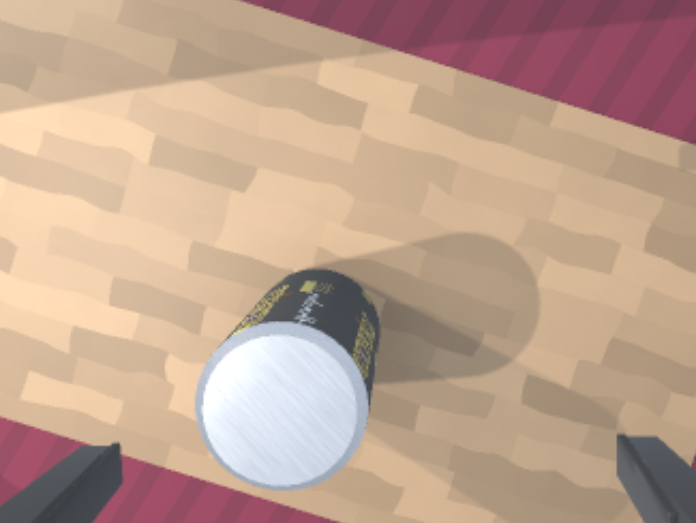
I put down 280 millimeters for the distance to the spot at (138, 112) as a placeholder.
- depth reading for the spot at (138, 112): 400 millimeters
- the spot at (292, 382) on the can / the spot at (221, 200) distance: 146 millimeters
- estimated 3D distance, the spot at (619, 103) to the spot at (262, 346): 225 millimeters
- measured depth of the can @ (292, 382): 290 millimeters
